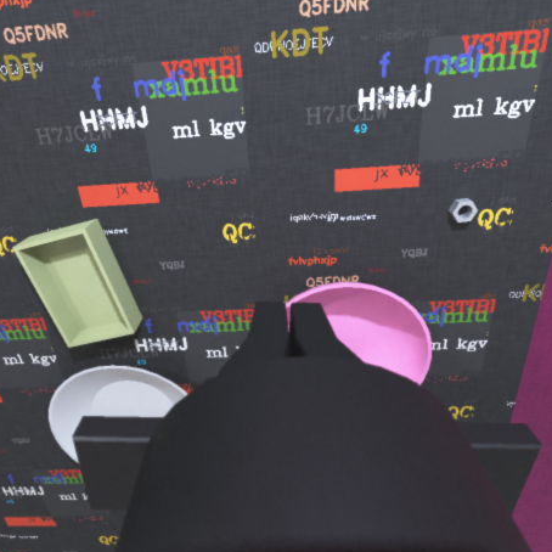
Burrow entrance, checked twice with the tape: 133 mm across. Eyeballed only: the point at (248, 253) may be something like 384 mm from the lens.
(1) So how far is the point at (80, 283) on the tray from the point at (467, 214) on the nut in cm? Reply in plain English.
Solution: I get 32.6cm.
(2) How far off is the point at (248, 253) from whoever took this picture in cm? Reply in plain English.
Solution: The point at (248, 253) sits about 33.1cm away.
